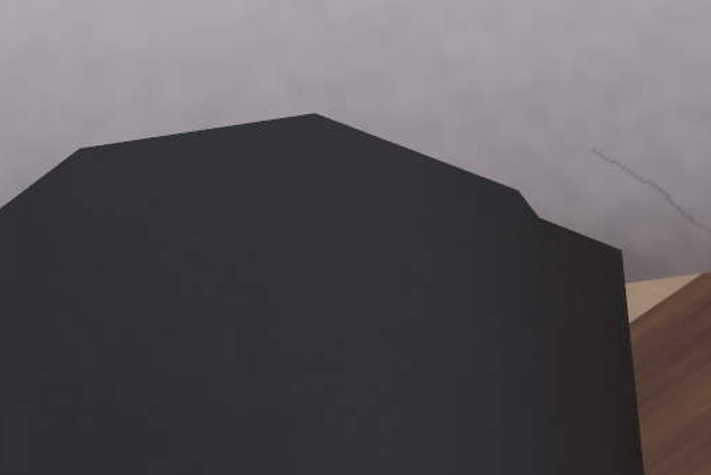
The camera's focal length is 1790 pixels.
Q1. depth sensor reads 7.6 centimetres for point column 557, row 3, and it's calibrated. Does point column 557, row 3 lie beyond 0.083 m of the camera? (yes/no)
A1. No

